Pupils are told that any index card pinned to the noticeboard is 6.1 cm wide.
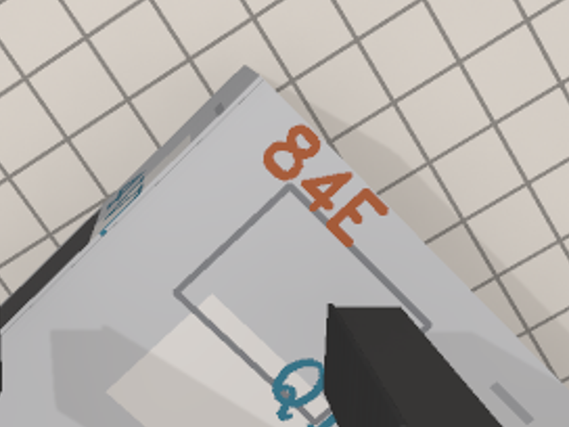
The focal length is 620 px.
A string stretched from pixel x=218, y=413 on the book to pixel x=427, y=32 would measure 10.3 cm.
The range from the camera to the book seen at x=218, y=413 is 14.5 cm.
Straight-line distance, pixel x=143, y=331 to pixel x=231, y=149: 4.5 cm.
